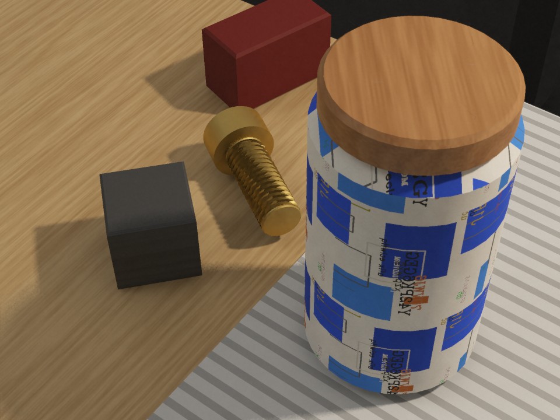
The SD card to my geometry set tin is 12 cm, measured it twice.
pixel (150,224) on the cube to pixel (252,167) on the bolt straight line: 6 cm
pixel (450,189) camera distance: 30 cm
